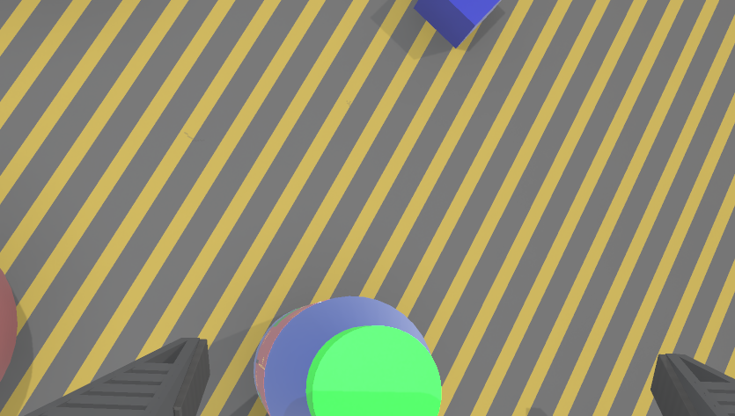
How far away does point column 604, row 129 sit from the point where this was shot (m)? About 0.315 metres
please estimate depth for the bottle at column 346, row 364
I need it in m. About 0.17 metres
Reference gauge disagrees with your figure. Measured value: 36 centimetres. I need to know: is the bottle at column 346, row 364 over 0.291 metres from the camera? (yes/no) Yes
